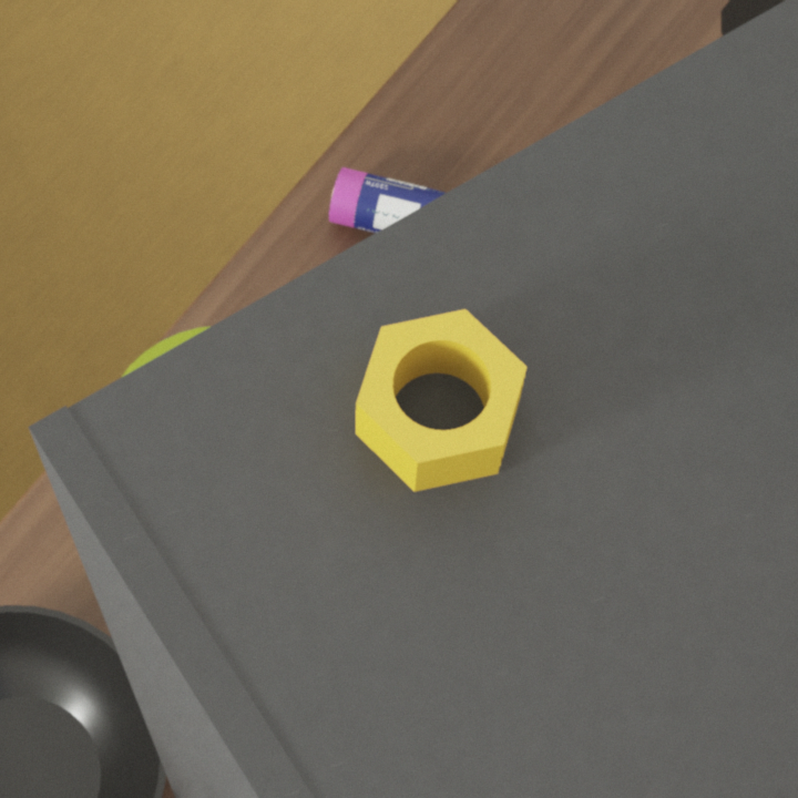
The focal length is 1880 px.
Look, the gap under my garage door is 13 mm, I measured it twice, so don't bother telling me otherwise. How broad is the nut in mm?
32 mm
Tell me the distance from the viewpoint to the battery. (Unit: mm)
866 mm
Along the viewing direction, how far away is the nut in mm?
406 mm
